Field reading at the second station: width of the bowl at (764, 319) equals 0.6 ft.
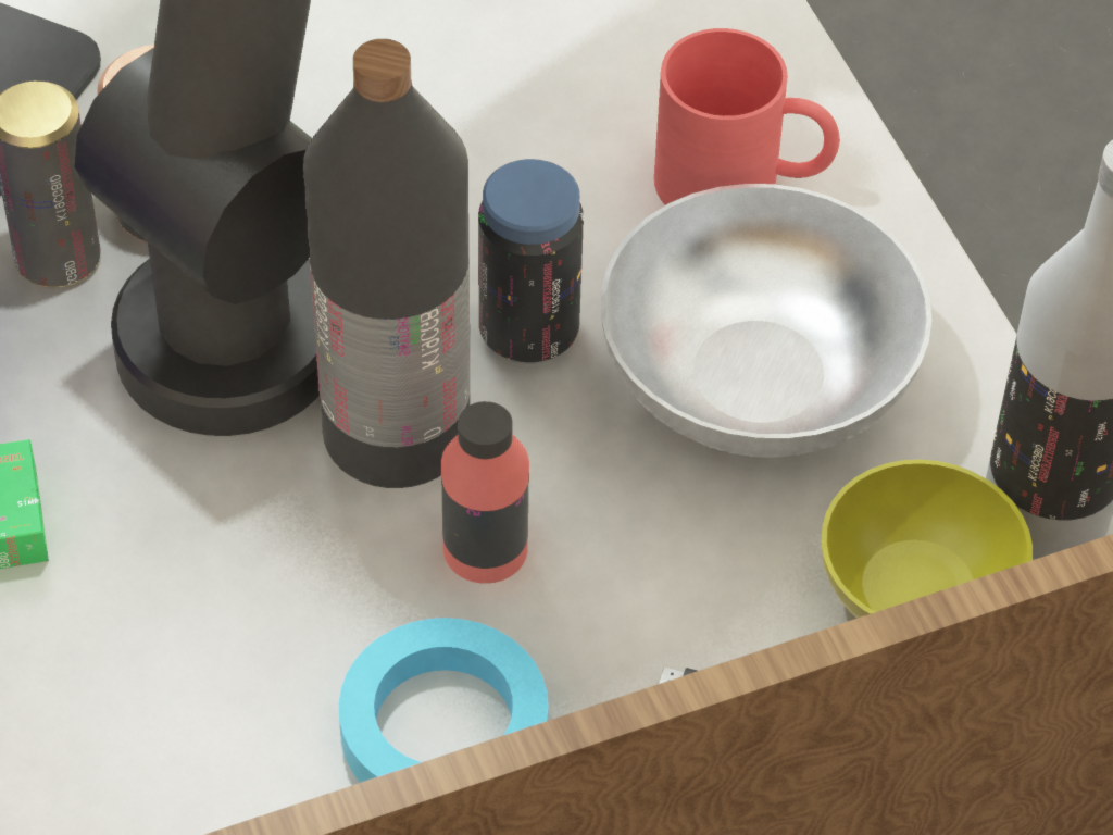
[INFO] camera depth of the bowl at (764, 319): 5.7 ft
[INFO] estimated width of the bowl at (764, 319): 0.6 ft
